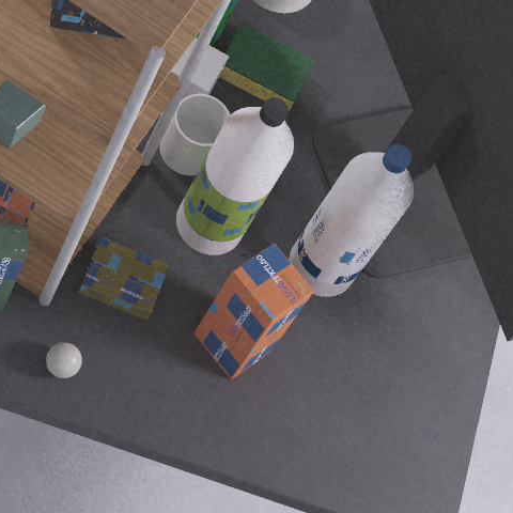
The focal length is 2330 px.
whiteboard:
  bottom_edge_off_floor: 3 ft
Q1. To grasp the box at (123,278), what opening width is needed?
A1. about 0.3 ft

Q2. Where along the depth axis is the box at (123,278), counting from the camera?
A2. about 9.3 ft

